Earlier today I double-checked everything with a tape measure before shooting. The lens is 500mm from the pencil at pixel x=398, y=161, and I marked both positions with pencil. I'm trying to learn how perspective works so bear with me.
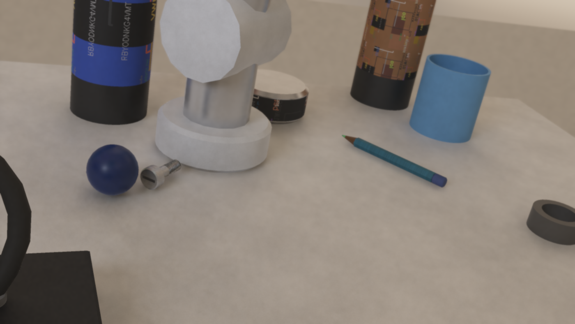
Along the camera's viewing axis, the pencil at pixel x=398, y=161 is 500mm out.
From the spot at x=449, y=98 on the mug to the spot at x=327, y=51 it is 2408mm.
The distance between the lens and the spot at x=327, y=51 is 2922mm.
